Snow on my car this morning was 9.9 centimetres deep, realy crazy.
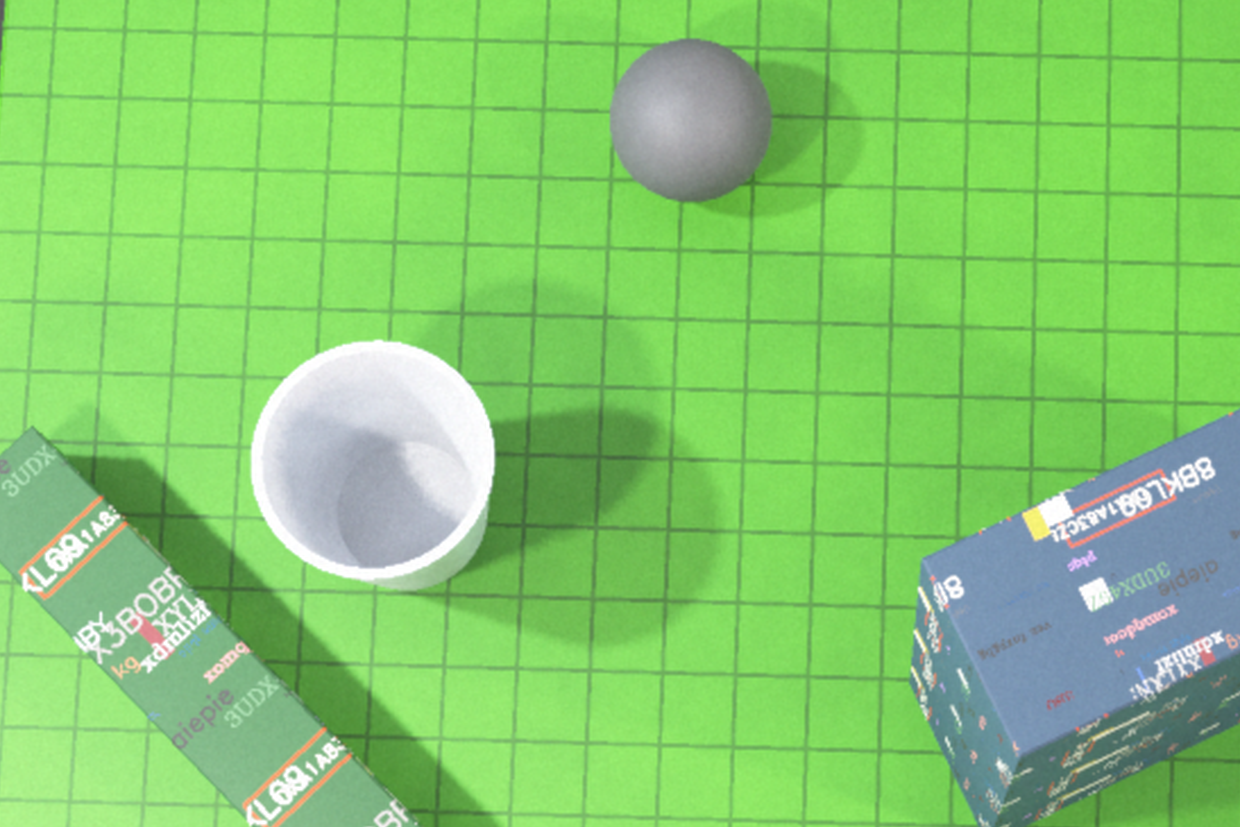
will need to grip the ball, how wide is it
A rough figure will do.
5 centimetres.
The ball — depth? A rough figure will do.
112 centimetres.
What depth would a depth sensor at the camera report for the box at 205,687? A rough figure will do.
109 centimetres.
